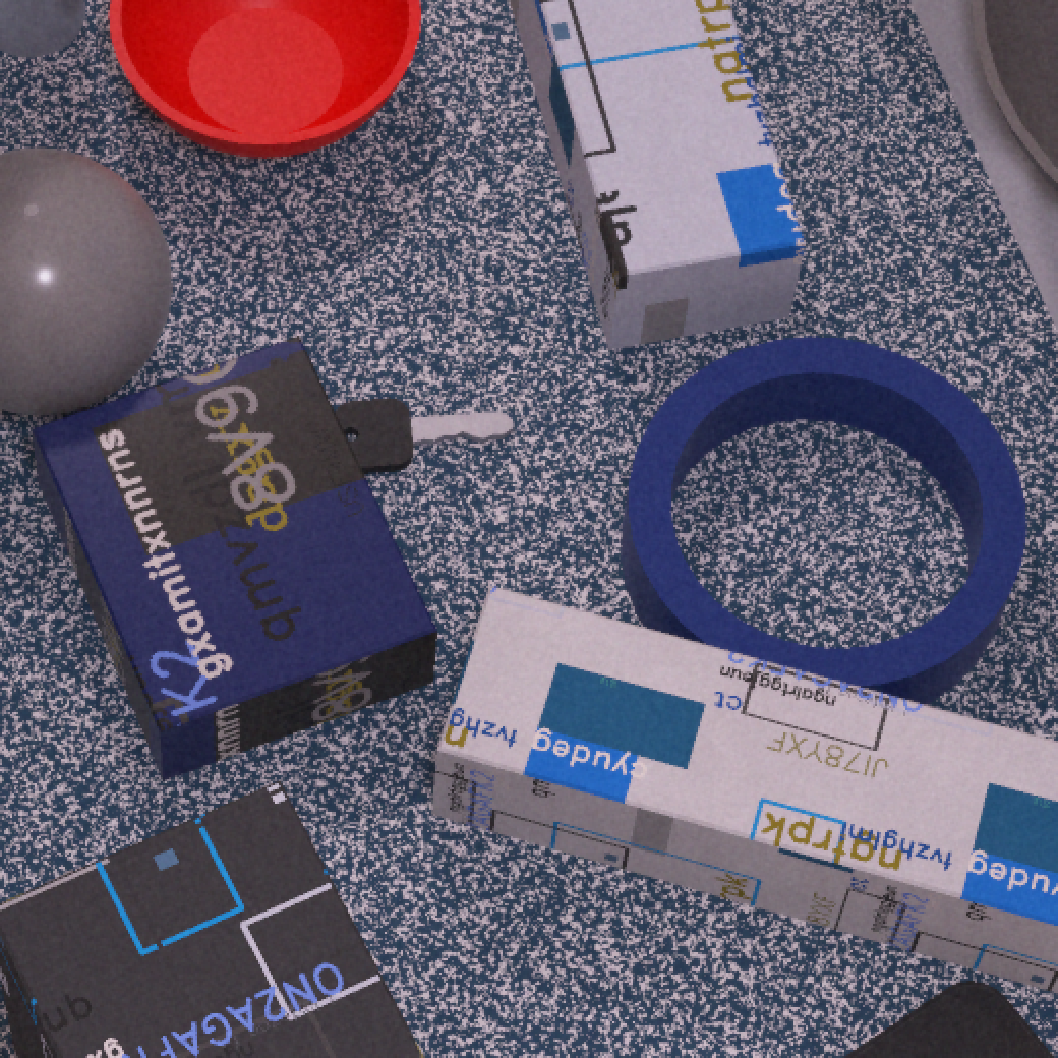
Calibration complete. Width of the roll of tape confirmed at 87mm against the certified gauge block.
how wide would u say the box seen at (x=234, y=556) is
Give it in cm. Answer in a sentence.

The span of the box seen at (x=234, y=556) from edge to edge is 6.6 centimetres.

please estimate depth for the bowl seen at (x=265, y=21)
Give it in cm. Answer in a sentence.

The range from the camera to the bowl seen at (x=265, y=21) is 92.8 centimetres.

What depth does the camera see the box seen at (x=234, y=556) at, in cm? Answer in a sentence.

The camera is separated from the box seen at (x=234, y=556) by 83.1 centimetres.

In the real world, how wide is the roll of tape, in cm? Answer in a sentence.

The width across the roll of tape works out to 8.7 centimetres.

